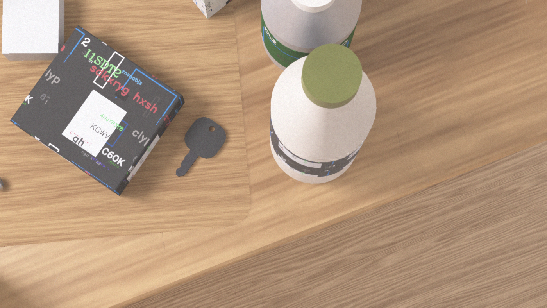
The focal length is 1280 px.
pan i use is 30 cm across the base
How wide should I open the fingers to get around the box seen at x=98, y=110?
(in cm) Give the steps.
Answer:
Distance ≈ 84.1 cm
Opposite edges: (43, 72), (153, 147)
Apparent size = √((153 - 43)² + (147 - 72)²) = 133 px
Actual size = distance × apparent size / focal length = 84.1 × 133 / 1280 = 8.7 cm
